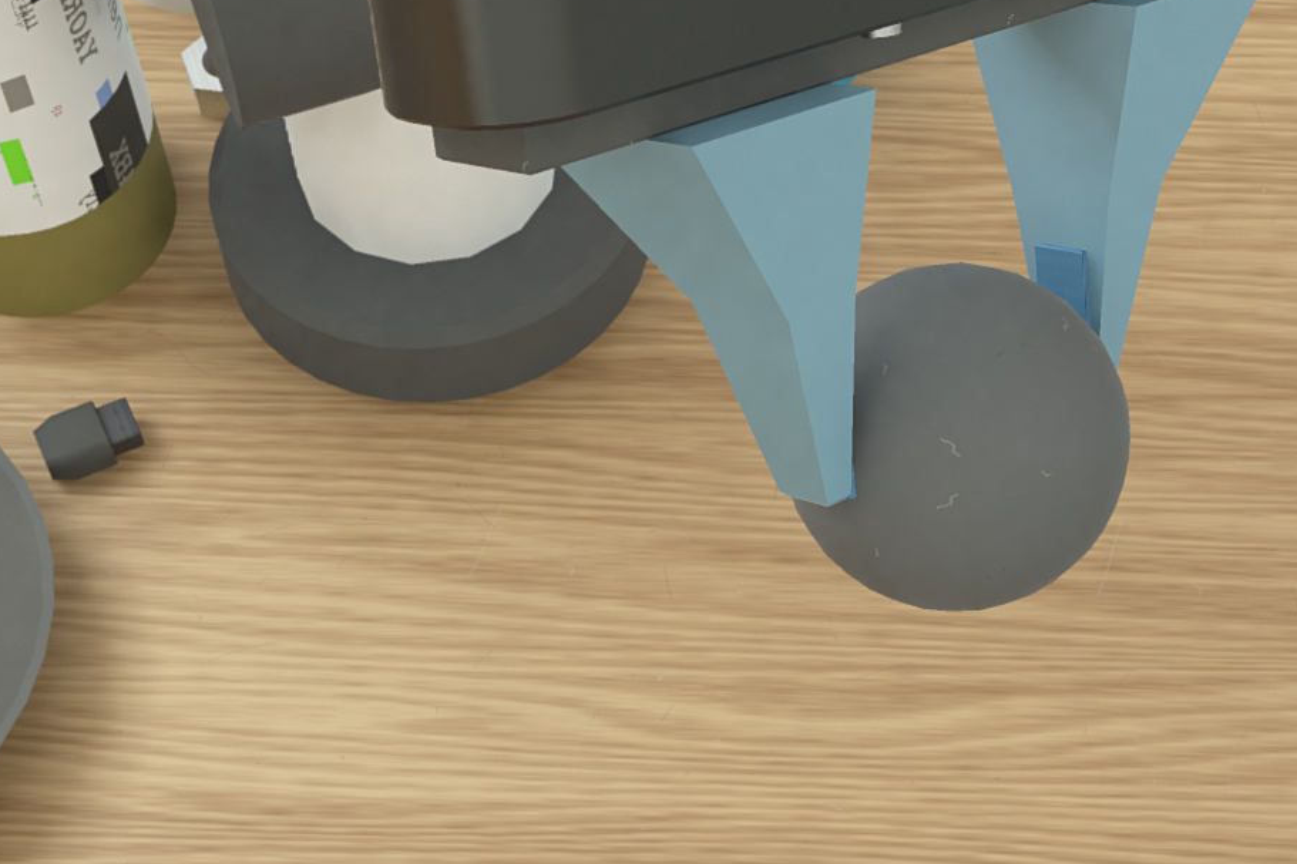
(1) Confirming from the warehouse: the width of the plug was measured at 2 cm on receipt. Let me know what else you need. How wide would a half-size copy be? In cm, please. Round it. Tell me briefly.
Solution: It works out to 1 cm.
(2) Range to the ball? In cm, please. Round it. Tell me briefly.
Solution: Seen from the camera, the ball lies at a depth of 24 cm.
